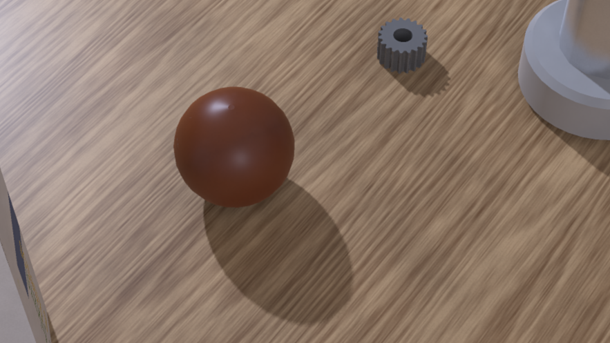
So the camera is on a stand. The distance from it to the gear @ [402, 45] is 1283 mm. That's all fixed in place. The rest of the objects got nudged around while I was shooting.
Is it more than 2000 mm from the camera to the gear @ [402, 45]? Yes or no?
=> no
